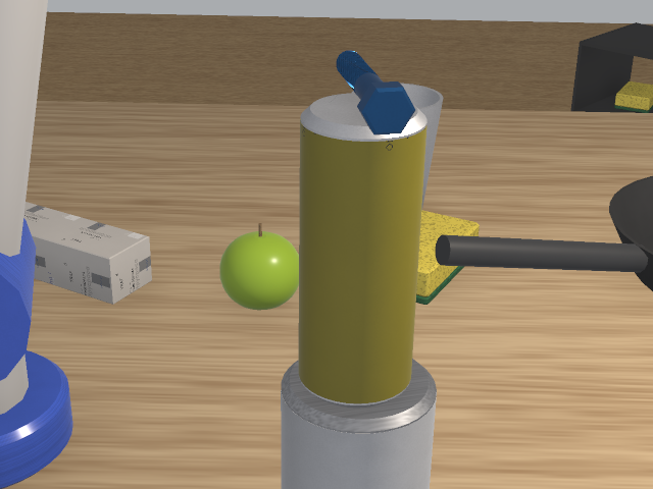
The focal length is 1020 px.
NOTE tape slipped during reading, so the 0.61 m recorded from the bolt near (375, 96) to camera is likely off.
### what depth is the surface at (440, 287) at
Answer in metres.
Its depth is about 0.8 m.

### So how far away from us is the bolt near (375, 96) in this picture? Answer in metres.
Estimated at 0.39 m.

